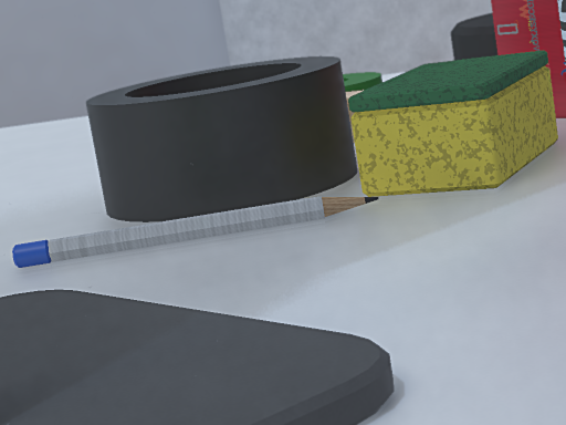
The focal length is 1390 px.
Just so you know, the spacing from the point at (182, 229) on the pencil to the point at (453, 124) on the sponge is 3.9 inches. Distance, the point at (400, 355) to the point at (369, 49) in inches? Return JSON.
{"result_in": 154.4}
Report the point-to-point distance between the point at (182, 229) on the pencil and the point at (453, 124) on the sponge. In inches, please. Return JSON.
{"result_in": 3.9}
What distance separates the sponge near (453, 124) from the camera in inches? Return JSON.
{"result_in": 18.7}
